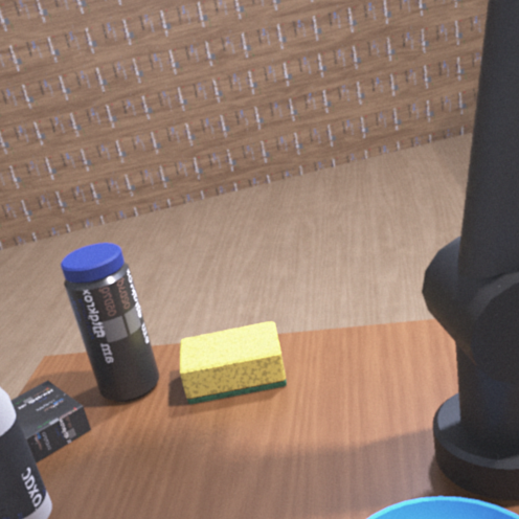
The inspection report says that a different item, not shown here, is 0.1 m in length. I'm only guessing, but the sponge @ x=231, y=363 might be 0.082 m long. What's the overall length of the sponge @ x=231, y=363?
0.093 m
